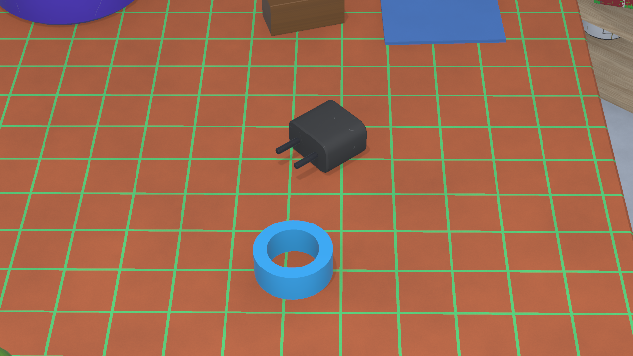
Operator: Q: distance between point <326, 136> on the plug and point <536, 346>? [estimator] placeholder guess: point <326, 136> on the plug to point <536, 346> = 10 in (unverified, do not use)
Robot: about 8 in
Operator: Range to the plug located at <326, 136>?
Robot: about 32 in
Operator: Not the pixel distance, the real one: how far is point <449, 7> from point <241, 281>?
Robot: about 13 in
